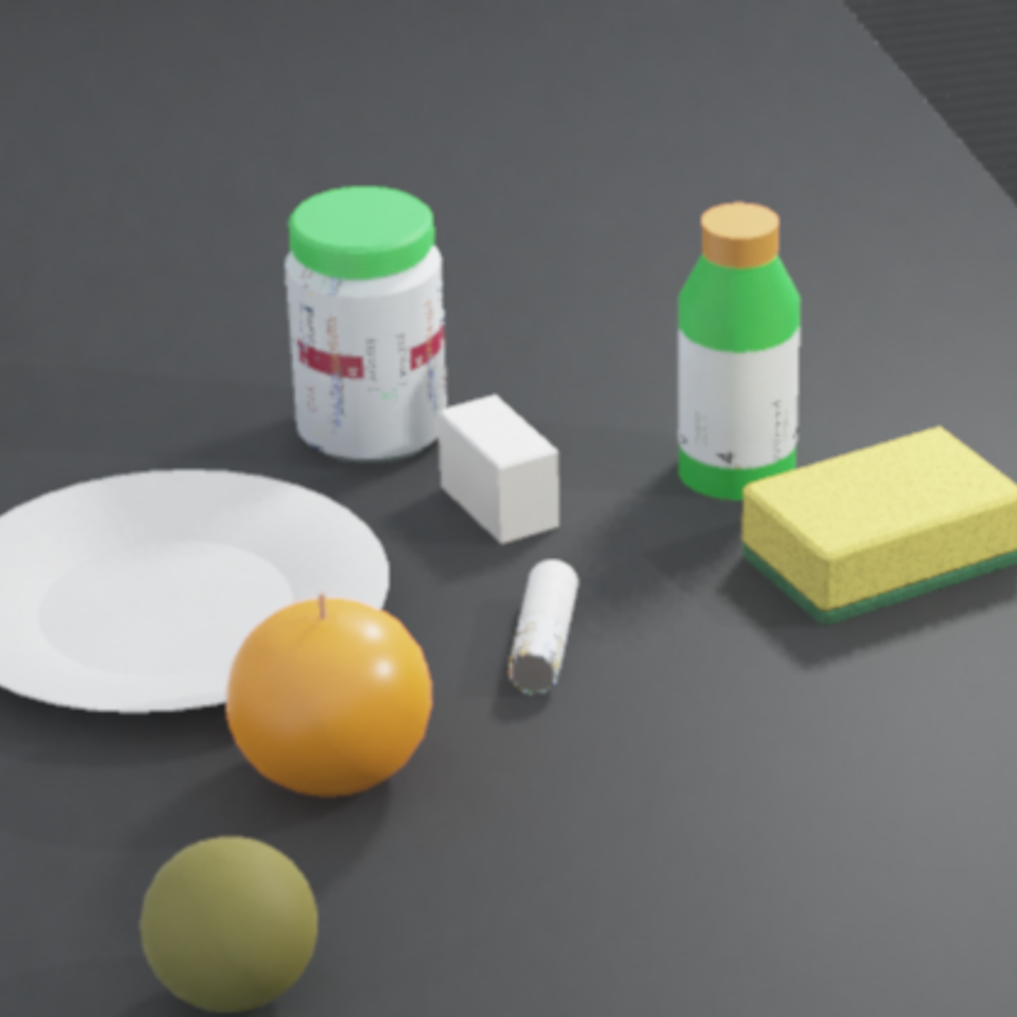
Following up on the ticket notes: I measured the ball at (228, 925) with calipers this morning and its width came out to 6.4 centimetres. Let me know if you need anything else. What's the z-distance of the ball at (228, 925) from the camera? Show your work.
Real span ≈ 6.4 cm (given)
Opposite edges: (151, 886), (306, 963)
Apparent span = √((306 − 151)² + (963 − 886)²) = 173 px
Focal length ≈ 3360 px
Distance from the camera = focal length × real span ÷ apparent span = 3360 × 6.4 ÷ 173 = 124.3 cm
